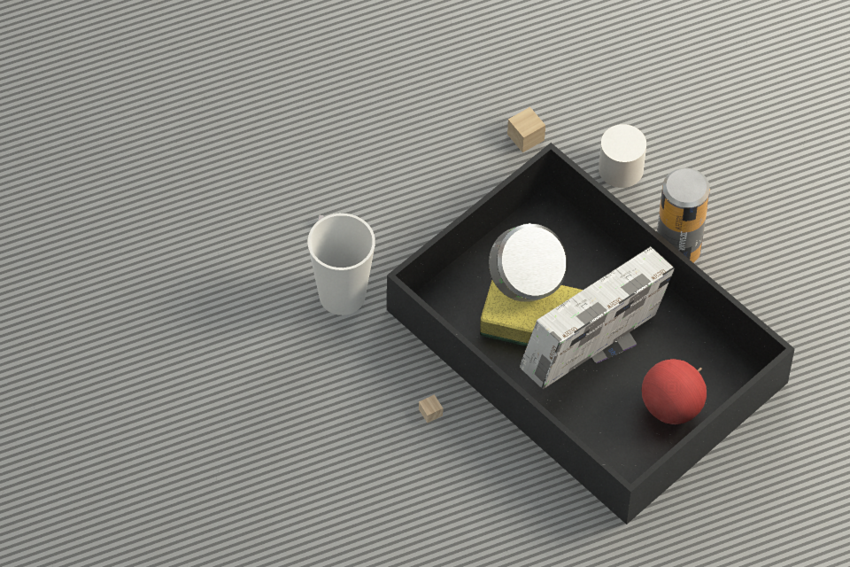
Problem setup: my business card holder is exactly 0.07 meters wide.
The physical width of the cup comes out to 0.06 meters.
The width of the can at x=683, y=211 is 0.05 meters.
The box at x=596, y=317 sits 3.79 meters from the camera.
